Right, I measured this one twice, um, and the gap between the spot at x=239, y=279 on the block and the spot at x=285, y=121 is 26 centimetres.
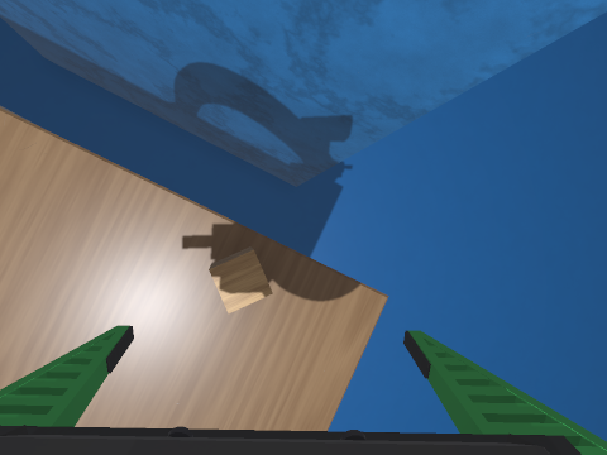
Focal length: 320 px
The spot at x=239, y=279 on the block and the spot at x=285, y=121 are 26 centimetres apart.
